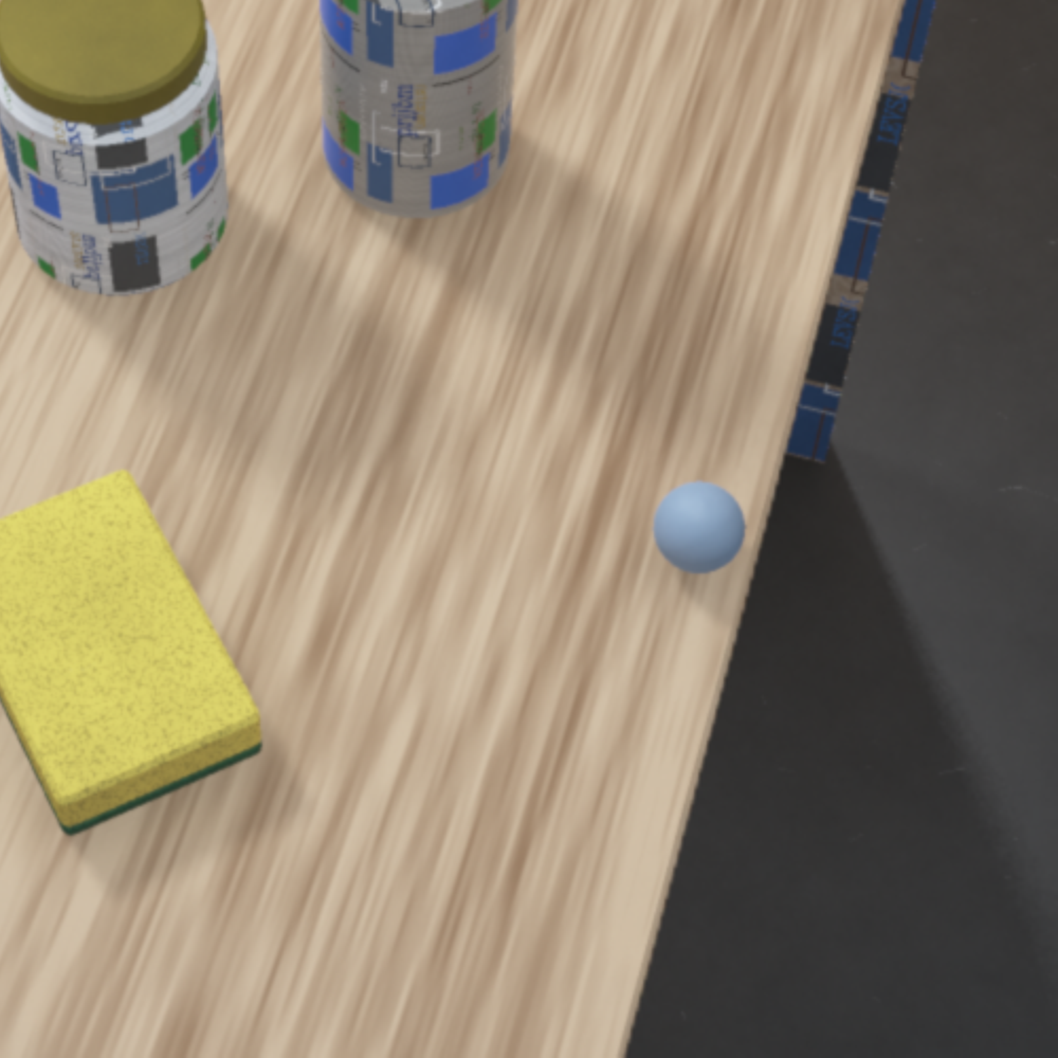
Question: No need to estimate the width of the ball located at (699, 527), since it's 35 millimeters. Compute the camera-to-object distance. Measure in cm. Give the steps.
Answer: Physical span = 3.5 cm (as stated)
Edges: (654, 527), (743, 527)
Apparent span = 743 - 654 = 89 px
Focal length: about 2750 px
Depth = focal length * physical span / apparent span = 2750 * 3.5 / 89 = 108.1 cm
